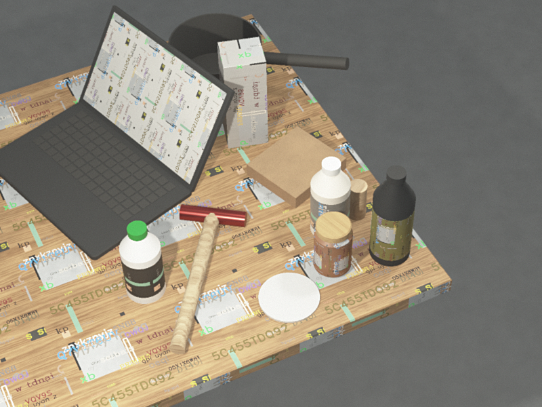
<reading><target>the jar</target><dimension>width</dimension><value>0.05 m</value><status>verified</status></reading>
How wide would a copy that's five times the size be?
0.25 m

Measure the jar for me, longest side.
around 0.09 m

